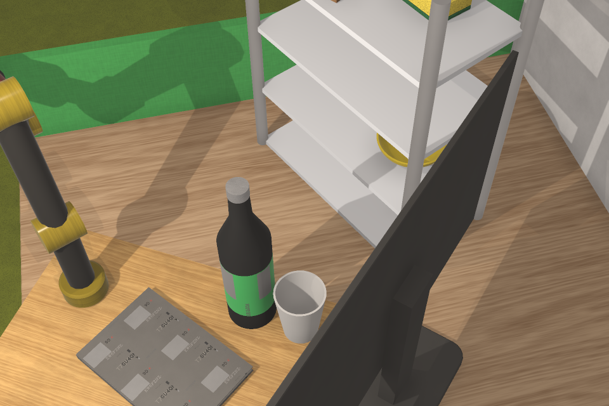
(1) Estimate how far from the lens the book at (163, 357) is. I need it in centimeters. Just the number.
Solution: 113.9
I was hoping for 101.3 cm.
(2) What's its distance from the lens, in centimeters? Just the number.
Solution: 113.9
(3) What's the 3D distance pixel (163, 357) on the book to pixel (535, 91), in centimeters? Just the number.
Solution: 87
